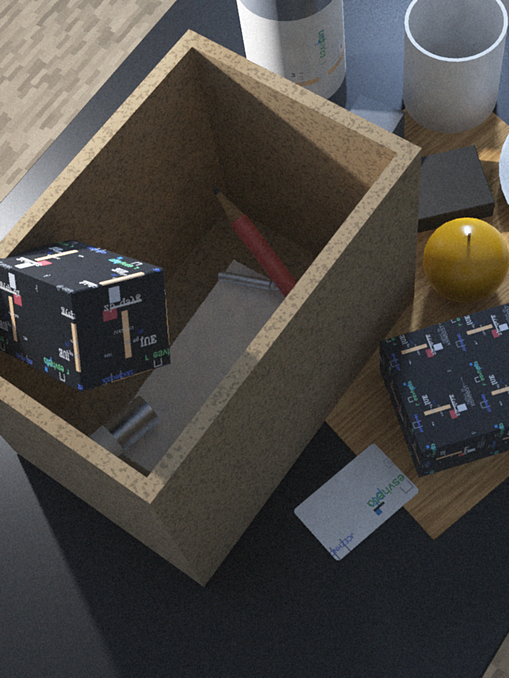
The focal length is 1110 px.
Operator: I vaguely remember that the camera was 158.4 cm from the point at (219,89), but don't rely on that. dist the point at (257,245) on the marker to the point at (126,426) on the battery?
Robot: 17.7 cm
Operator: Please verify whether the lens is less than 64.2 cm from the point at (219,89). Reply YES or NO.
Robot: NO
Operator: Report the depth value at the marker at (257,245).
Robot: Roughly 88 cm.
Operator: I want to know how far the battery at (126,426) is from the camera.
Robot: It's about 84.4 cm away.
